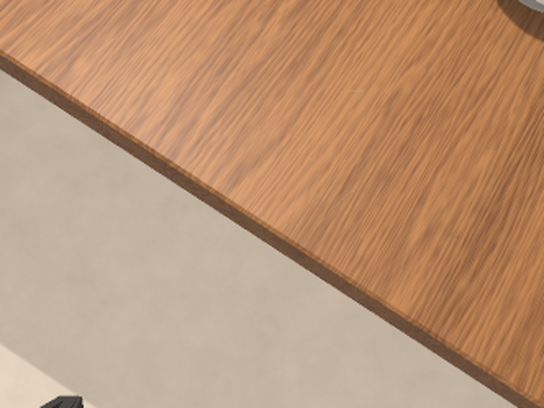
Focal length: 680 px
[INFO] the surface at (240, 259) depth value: 113 centimeters
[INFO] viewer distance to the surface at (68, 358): 105 centimeters
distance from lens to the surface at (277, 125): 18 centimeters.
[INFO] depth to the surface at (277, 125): 18 centimeters
